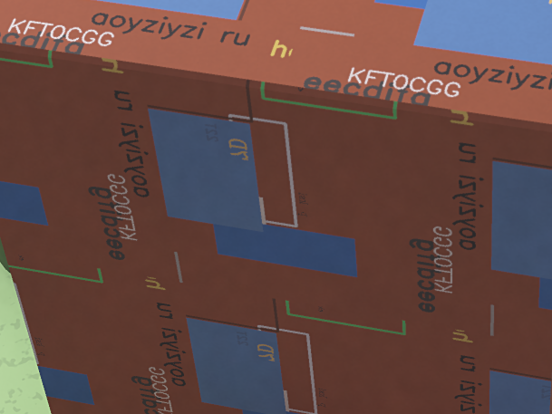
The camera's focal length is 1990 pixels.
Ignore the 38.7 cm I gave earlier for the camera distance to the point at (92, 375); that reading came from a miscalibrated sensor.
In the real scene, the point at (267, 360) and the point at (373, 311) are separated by 2.8 cm, point to point.
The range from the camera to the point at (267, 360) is 34.6 cm.
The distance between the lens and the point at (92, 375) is 36.5 cm.
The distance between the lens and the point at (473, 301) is 31.7 cm.
